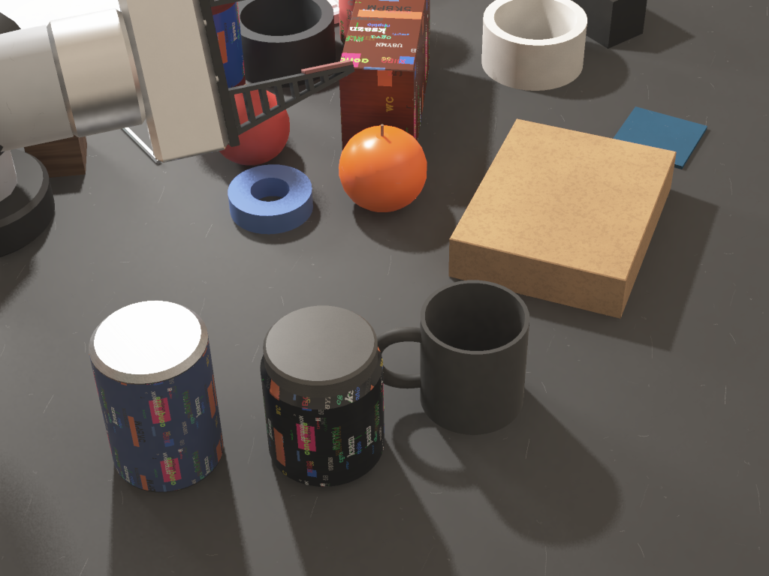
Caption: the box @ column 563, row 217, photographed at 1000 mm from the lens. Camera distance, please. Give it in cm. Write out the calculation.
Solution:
Depth: about 100.0 cm, as given
There's nothing to calculate: the depth is 100.0 cm.
